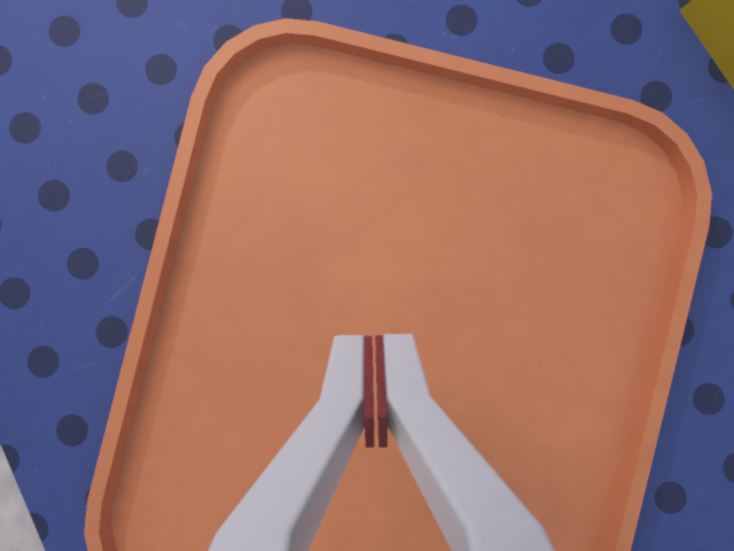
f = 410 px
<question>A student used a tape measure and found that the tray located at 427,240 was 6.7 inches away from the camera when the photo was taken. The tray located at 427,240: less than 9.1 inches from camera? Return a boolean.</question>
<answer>true</answer>
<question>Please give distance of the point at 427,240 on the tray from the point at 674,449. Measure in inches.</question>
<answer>5.4</answer>
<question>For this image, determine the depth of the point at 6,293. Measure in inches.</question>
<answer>6.8</answer>
